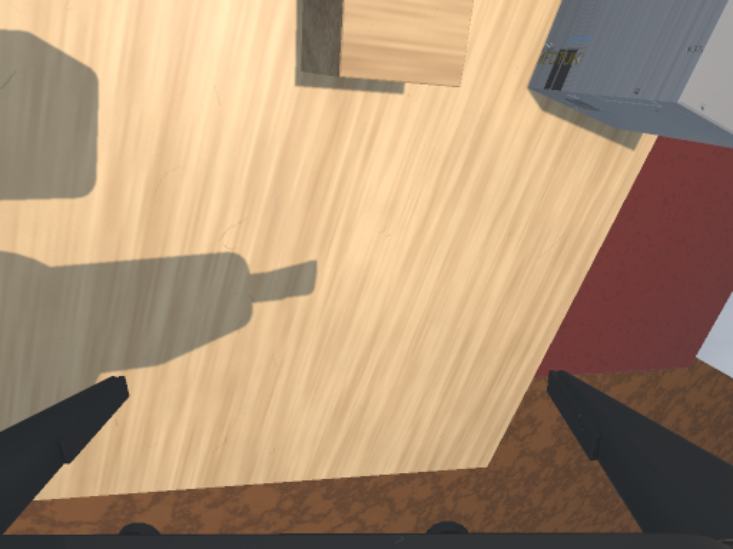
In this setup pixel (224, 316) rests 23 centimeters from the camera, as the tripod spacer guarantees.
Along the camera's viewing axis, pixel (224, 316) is 23 centimeters out.
